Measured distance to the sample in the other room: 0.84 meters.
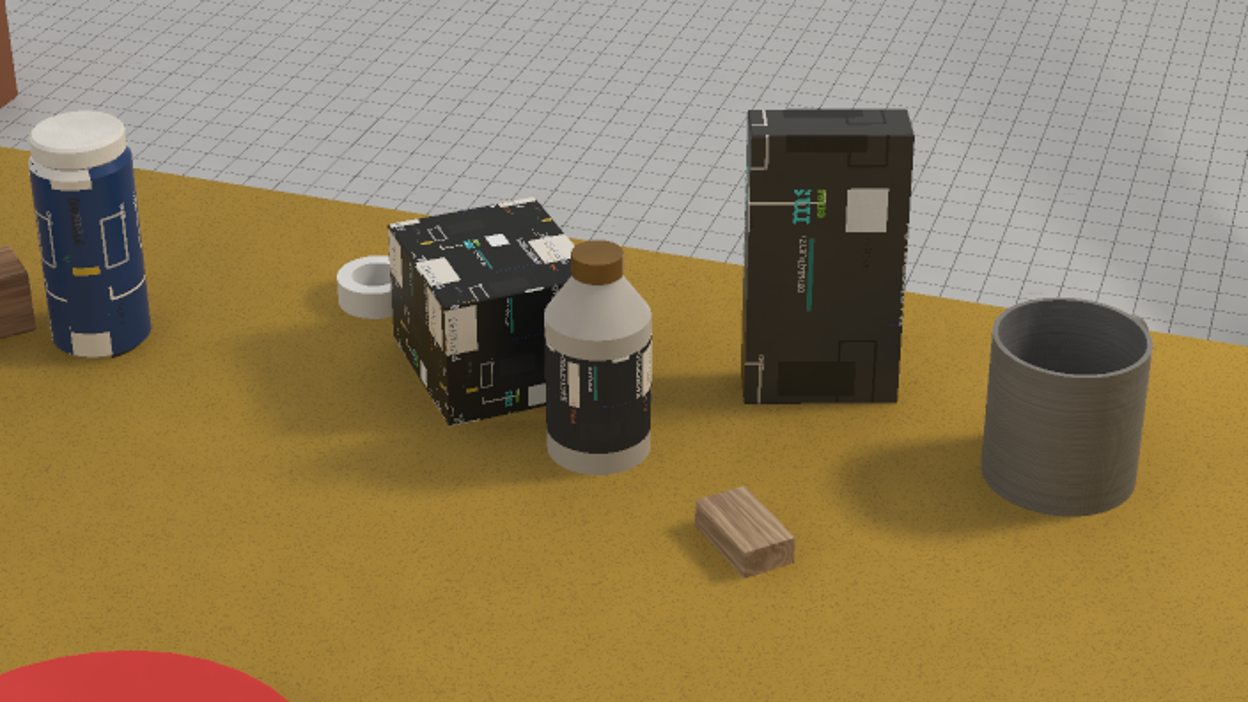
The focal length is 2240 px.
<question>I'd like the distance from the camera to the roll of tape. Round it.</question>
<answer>Somewhere near 1.5 meters.</answer>
